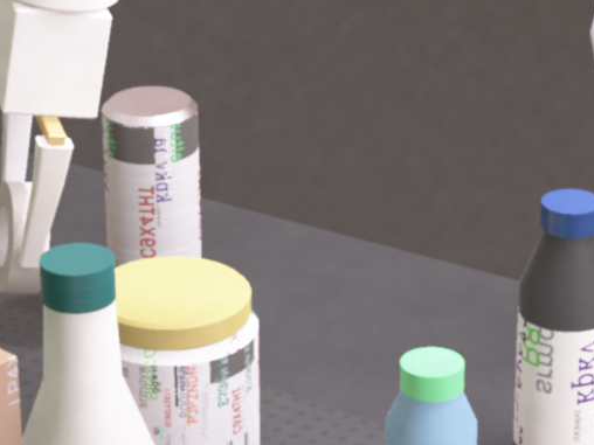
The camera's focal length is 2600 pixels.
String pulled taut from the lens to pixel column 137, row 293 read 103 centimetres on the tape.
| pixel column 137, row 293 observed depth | 103 centimetres |
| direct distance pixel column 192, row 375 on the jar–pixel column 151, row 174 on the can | 16 centimetres |
